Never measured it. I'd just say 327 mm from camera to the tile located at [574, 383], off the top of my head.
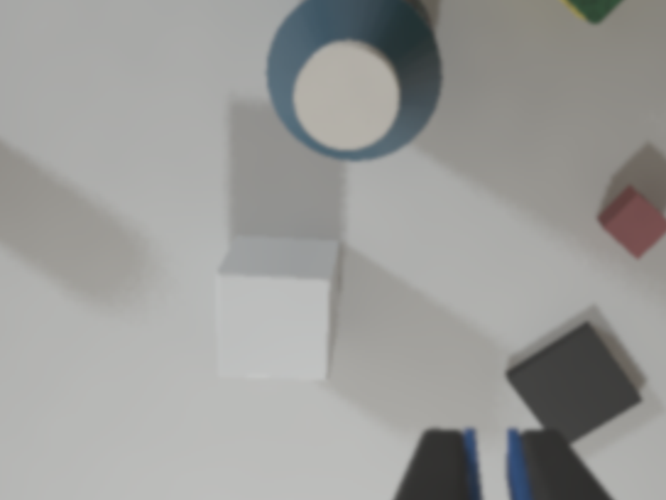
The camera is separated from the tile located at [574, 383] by 425 mm.
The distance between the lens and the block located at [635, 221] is 387 mm.
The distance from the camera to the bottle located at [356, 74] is 254 mm.
